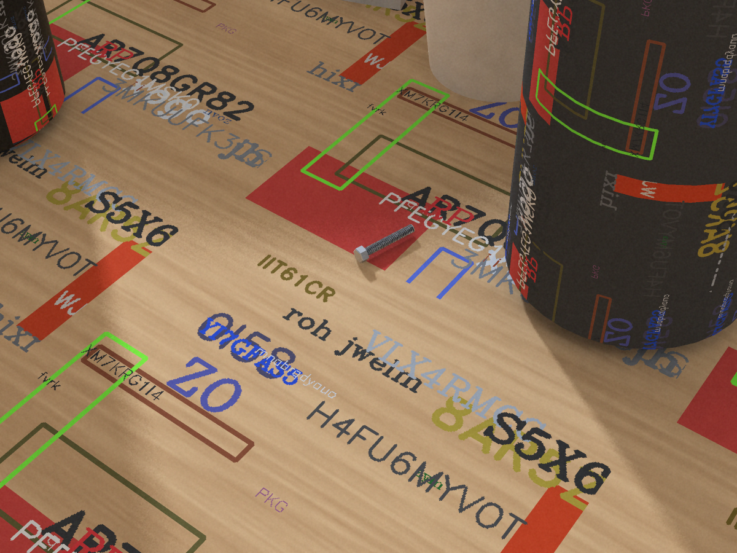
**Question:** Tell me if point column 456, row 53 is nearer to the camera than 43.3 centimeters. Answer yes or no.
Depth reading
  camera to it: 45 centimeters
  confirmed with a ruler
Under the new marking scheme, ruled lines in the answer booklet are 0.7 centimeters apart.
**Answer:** No

